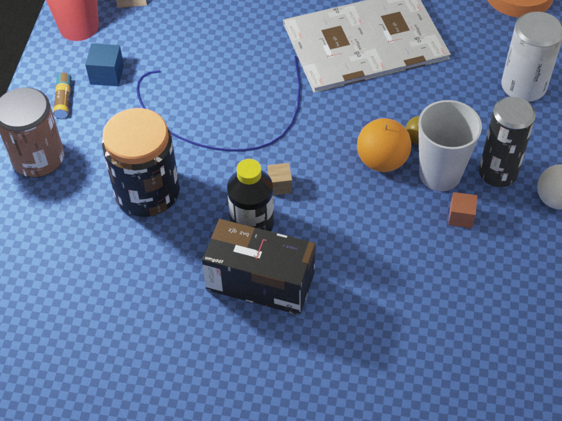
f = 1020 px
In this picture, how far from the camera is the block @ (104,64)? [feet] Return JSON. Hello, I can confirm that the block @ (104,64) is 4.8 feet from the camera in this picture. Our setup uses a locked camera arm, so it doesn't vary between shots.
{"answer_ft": 4.8}
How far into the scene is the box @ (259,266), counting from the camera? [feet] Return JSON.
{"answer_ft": 4}
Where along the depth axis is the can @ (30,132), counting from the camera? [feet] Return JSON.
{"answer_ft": 4.3}
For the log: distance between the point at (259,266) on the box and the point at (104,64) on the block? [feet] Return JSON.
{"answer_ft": 1.4}
